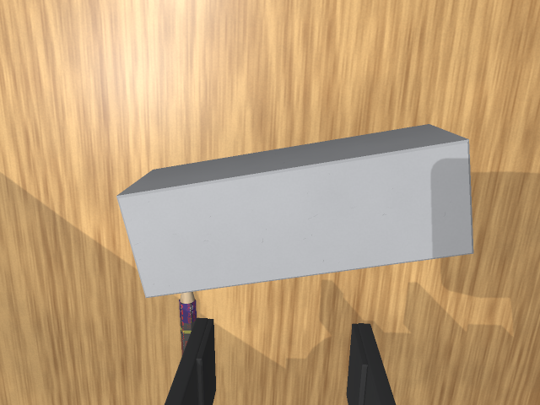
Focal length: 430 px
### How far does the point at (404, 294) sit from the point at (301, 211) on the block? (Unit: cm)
A string stretched from the point at (301, 211) on the block to the point at (404, 294) would measure 9.7 cm.

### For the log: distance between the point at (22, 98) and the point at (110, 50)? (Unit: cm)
The straight-line distance between the point at (22, 98) and the point at (110, 50) is 5 cm.

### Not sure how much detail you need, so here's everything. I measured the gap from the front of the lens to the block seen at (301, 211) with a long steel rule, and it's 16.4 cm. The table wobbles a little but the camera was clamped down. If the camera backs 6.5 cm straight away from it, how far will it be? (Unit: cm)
It works out to 22.9 cm.

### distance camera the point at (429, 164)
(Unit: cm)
Along the camera's viewing axis, the point at (429, 164) is 15.6 cm out.

